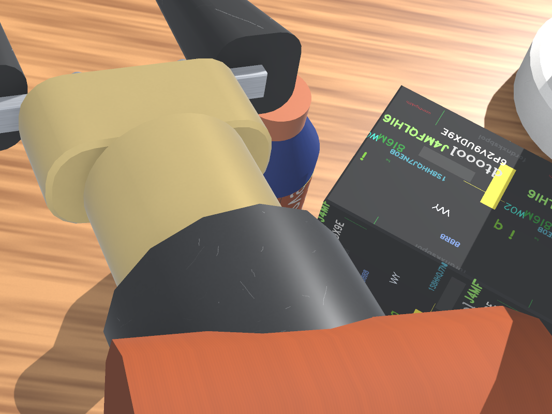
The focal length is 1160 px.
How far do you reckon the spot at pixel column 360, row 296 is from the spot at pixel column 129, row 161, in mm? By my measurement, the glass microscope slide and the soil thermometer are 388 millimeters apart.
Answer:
79
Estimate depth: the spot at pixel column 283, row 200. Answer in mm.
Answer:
507
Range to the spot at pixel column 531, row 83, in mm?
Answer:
617
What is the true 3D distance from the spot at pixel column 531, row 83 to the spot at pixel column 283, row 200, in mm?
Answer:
183
